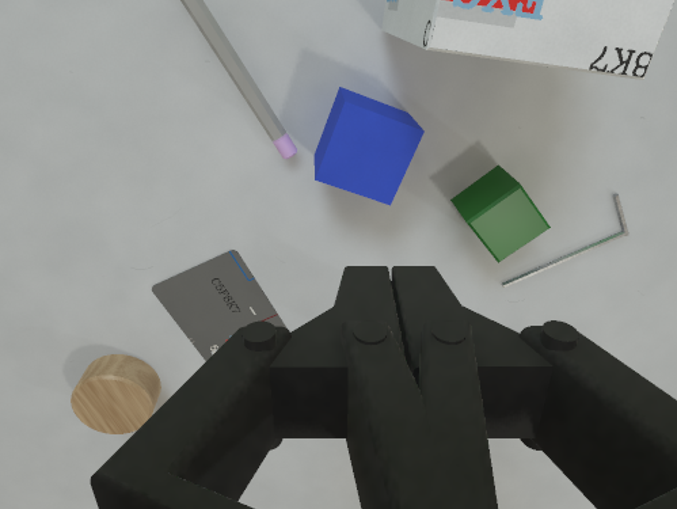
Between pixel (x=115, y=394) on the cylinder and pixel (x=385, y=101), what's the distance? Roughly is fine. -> 22 cm.
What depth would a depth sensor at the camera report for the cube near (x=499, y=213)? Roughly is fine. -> 22 cm.
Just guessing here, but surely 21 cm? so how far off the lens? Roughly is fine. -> 22 cm.
